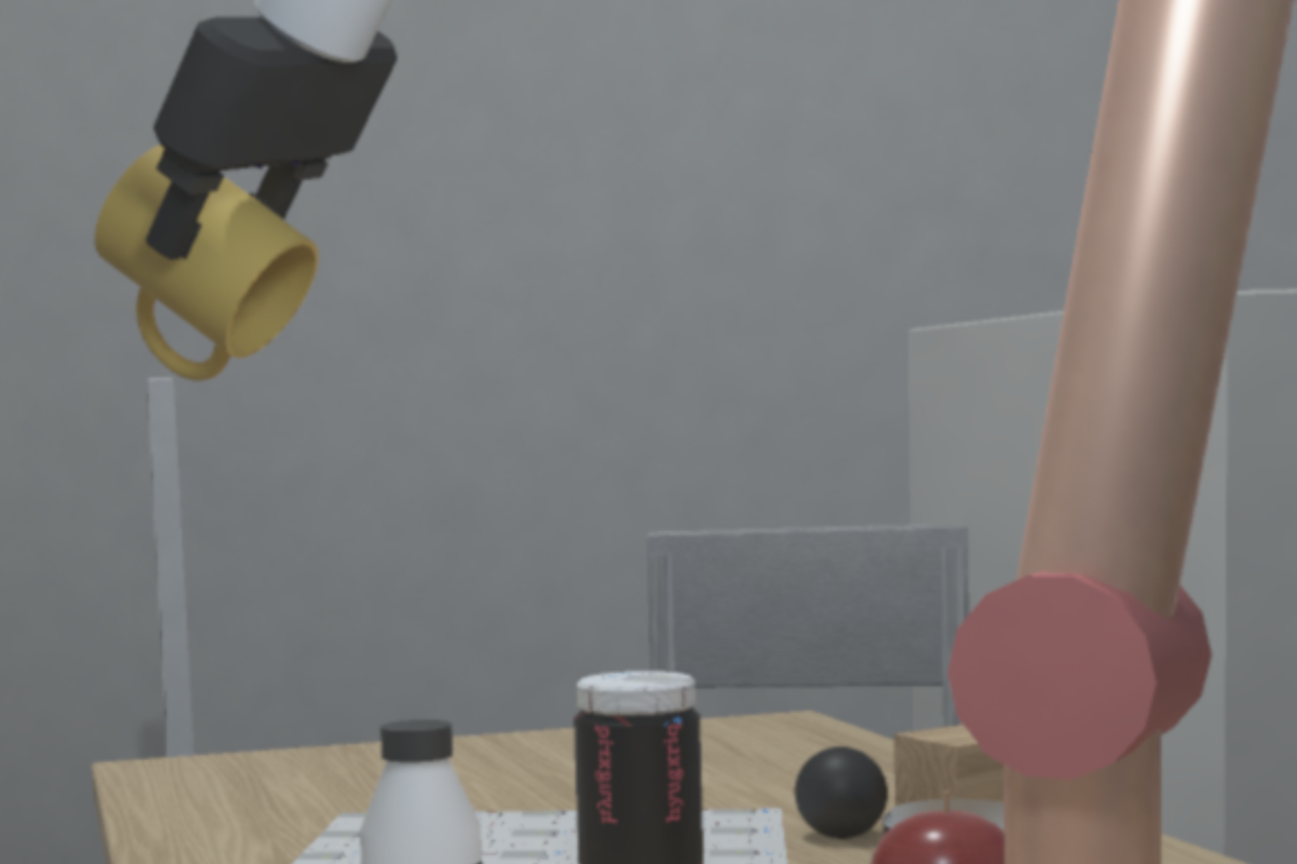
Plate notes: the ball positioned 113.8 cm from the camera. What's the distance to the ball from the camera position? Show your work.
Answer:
Distance from the camera ≈ 113.8 cm (given)
So the depth is 113.8 cm.
